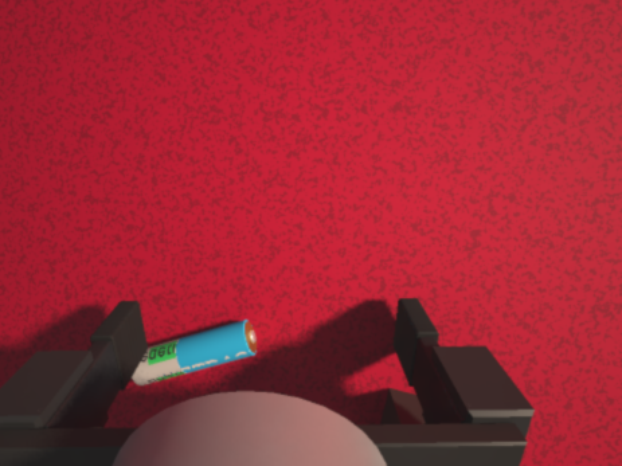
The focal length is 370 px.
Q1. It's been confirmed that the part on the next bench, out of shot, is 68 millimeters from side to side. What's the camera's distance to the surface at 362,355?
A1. 151 millimeters

